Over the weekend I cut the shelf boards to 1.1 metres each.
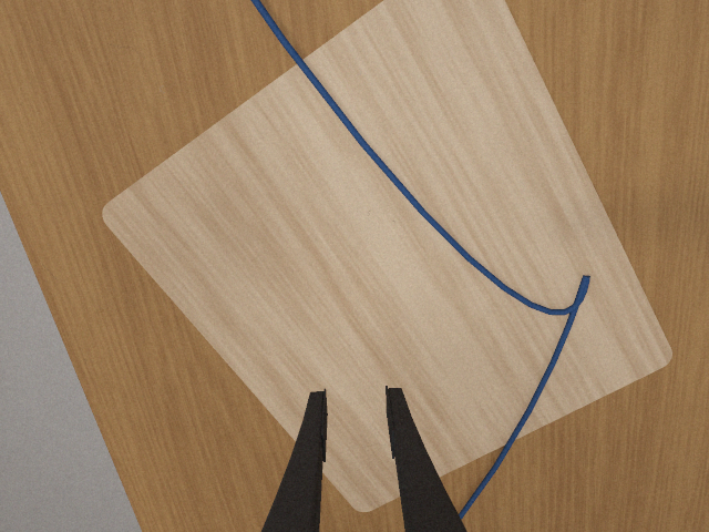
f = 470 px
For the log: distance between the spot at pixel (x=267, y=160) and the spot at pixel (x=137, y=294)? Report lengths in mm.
About 128 mm apart.
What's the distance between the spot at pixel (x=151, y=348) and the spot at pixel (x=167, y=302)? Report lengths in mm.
~39 mm
